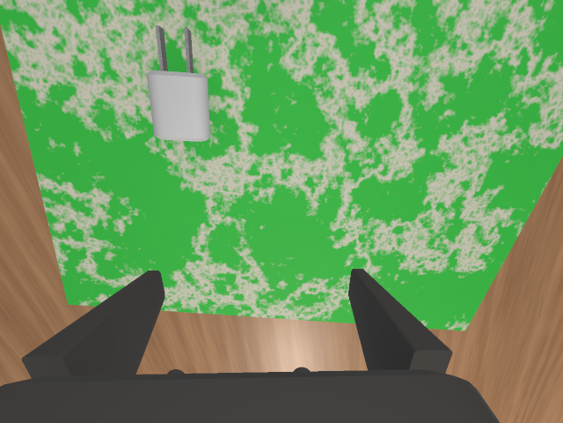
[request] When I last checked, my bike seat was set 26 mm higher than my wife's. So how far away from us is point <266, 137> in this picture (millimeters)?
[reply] 152 mm.
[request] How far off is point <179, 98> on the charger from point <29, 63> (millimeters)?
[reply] 80 mm.
